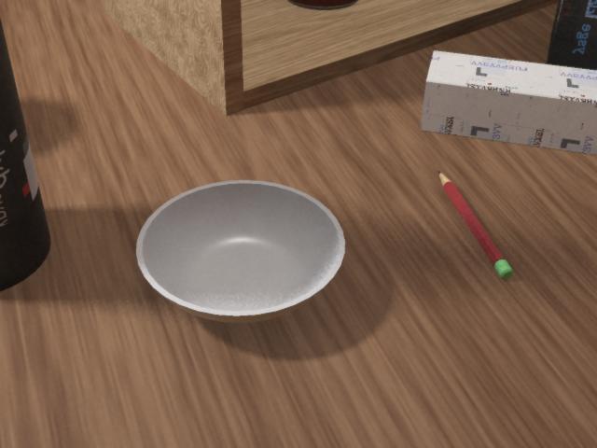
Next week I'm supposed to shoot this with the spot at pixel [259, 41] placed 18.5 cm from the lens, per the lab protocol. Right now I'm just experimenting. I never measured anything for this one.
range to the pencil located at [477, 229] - 47.1 cm
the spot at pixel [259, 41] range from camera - 63.2 cm
